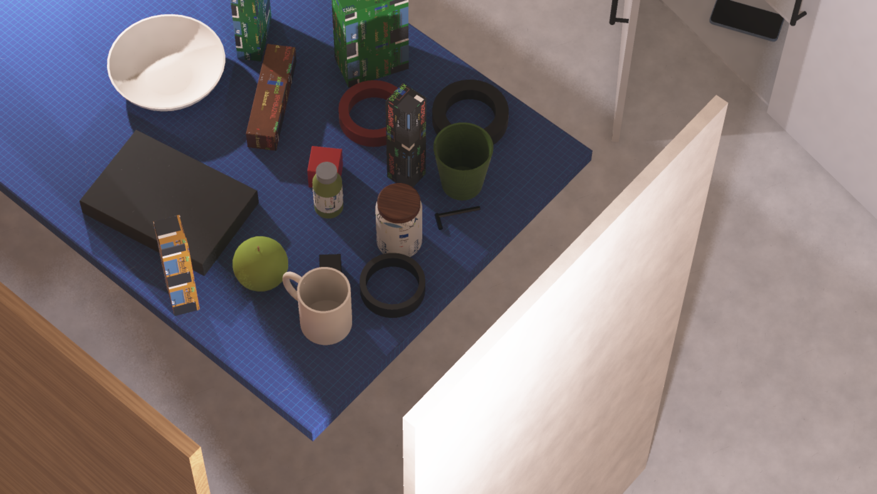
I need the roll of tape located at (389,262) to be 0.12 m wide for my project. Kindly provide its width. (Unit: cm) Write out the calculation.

Distance from the camera ≈ 286.5 cm
Edges: (359, 285), (425, 285)
Span in the image = 425 − 359 = 66 px
Focal length ≈ 2020 px
Real span = distance from the camera × span in the image / focal length = 286.5 × 66 / 2020 = 9.4 cm
